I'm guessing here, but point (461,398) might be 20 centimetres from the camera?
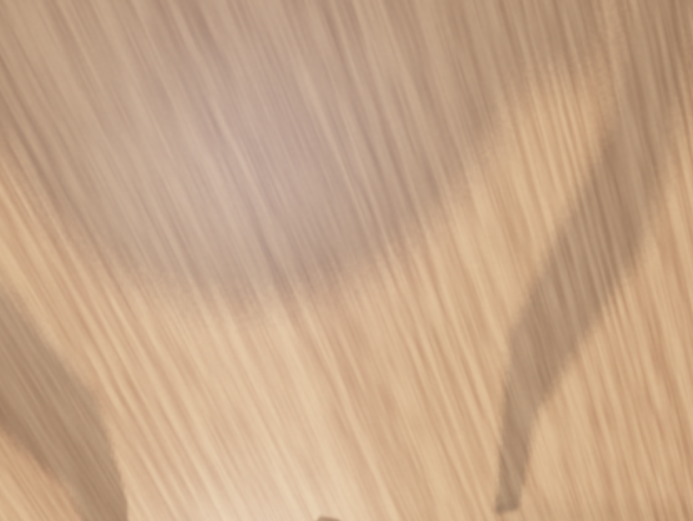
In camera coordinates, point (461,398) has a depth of 15 centimetres.
